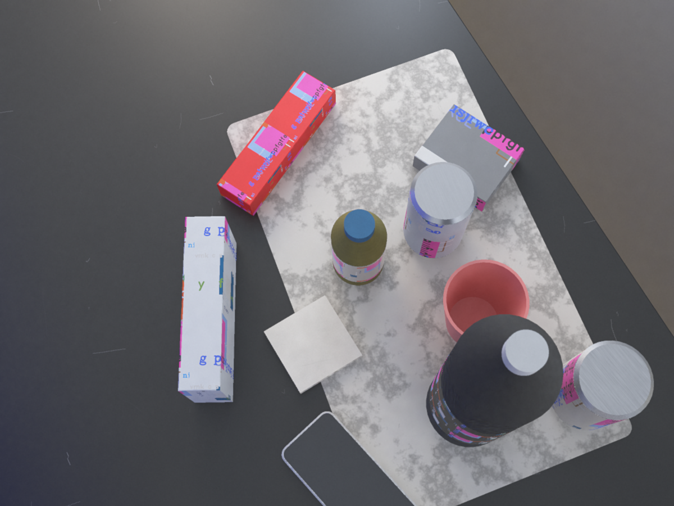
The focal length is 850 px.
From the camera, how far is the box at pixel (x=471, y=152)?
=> 938 millimeters.
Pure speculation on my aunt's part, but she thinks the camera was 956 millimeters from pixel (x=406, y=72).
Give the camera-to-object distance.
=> 1002 millimeters.
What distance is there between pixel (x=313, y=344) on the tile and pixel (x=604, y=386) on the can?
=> 298 millimeters.
